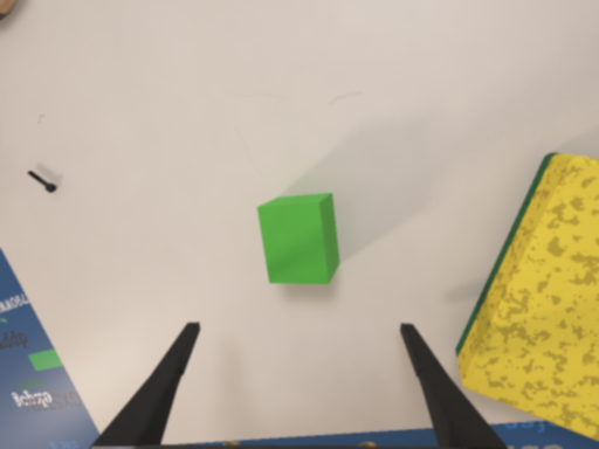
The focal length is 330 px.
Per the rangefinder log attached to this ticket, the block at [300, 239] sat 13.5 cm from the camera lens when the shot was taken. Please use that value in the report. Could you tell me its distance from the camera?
13.5 cm
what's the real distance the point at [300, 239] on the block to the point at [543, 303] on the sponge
about 8.9 cm
